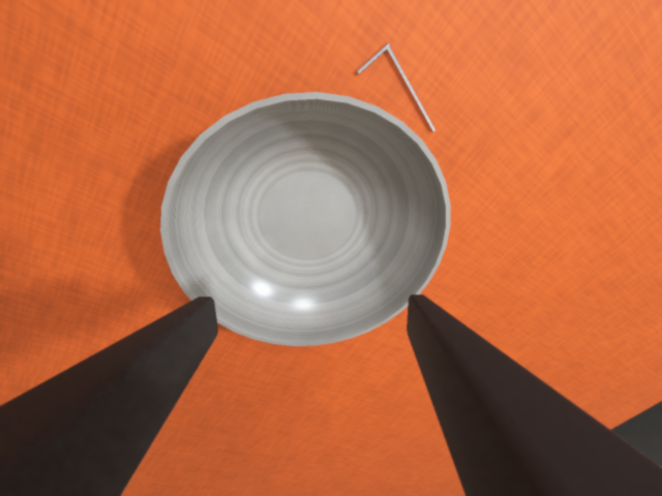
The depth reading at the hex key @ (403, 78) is 193 millimeters.
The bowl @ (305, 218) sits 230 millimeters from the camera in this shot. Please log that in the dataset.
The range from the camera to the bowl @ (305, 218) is 230 millimeters.
